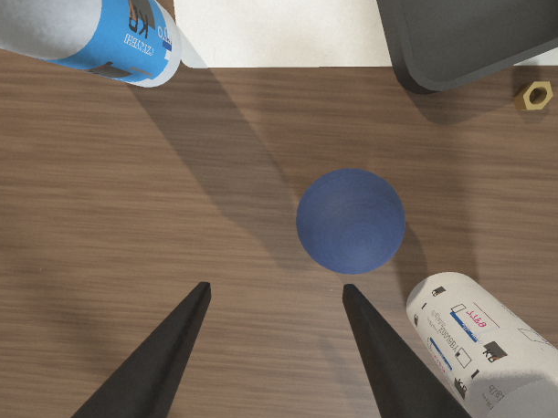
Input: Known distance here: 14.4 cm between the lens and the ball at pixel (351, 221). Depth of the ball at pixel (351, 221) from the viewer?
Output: 14.4 cm.
